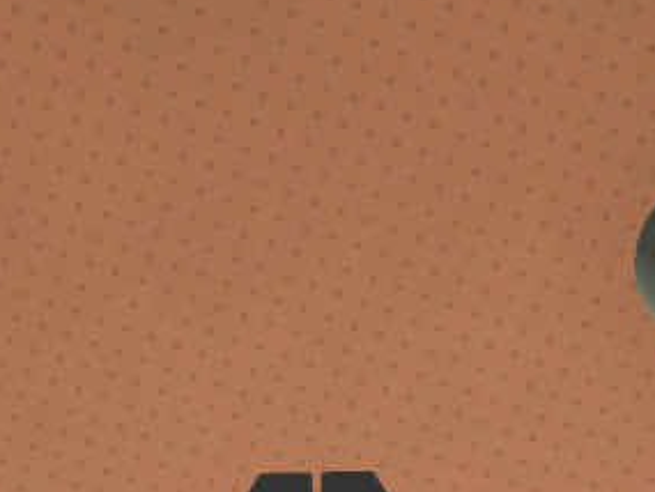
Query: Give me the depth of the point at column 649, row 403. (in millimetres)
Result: It's roughly 357 mm from the lens.
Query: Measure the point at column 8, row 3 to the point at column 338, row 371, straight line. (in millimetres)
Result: Close to 150 mm.
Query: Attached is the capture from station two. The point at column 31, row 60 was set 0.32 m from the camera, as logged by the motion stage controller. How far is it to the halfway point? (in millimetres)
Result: That would be 160 mm.
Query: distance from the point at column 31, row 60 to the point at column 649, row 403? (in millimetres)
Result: 216 mm
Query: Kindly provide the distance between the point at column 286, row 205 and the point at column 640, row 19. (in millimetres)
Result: Straight line: 114 mm.
